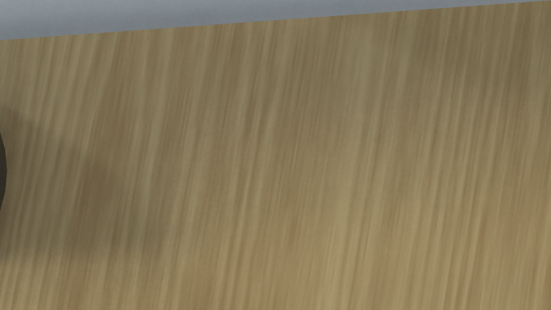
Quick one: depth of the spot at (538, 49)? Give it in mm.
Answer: 675
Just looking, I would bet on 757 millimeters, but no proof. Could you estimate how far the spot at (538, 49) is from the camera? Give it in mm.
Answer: 675
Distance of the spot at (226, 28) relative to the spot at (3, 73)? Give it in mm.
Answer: 75
